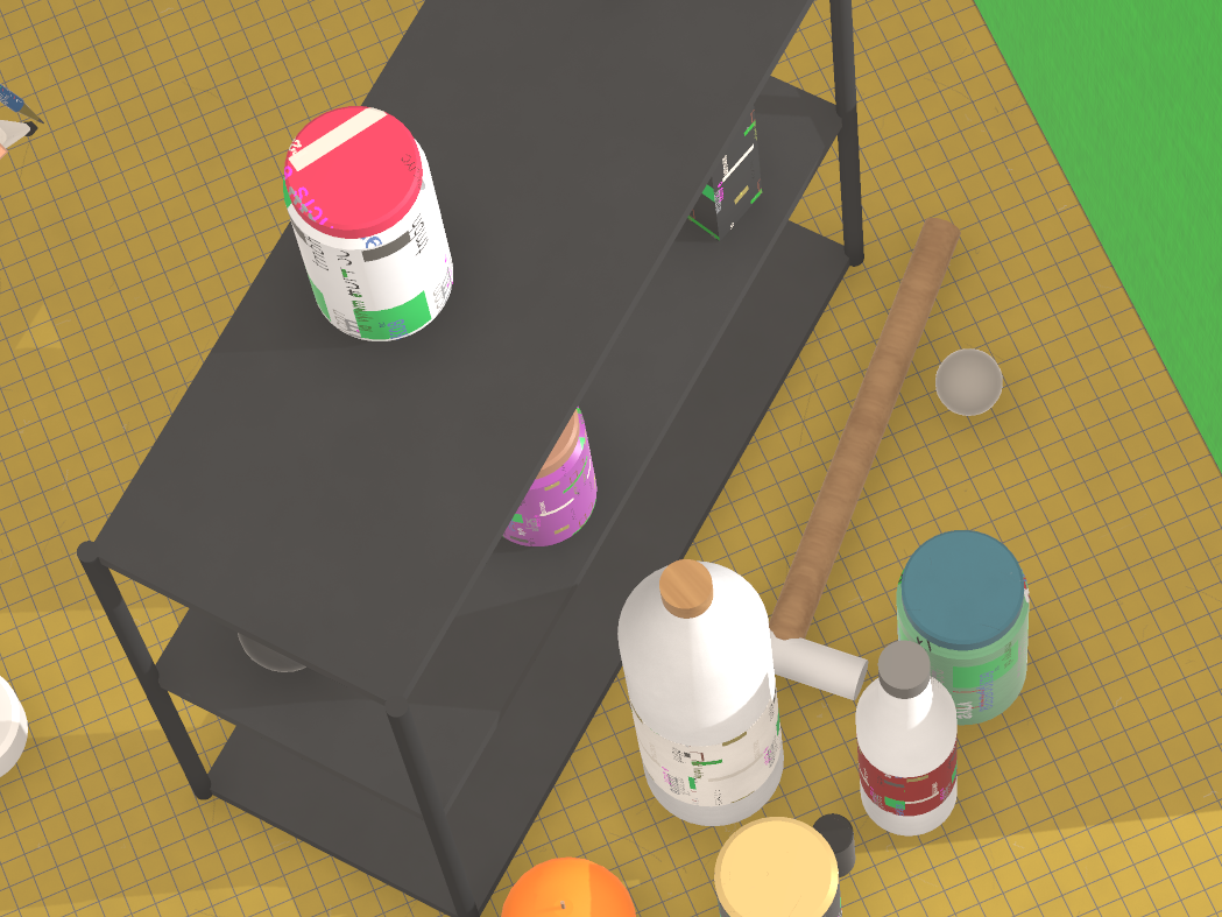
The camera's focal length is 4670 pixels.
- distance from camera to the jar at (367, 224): 2.45 m
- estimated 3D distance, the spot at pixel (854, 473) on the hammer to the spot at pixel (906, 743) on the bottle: 0.26 m
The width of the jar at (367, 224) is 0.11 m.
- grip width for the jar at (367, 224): 0.11 m
